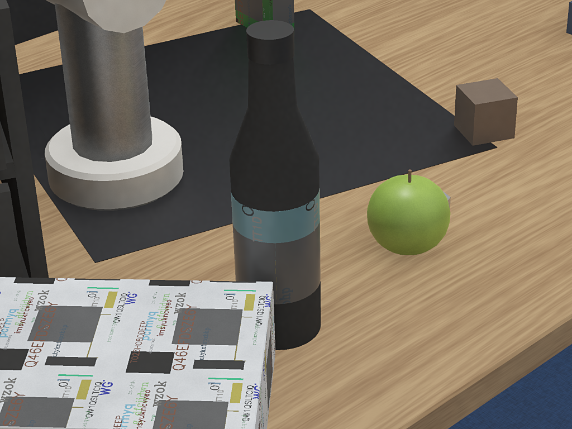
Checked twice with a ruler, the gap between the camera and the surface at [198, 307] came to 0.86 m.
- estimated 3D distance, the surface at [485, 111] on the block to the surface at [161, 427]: 0.51 m
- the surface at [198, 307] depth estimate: 0.86 m
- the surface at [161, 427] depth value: 0.76 m
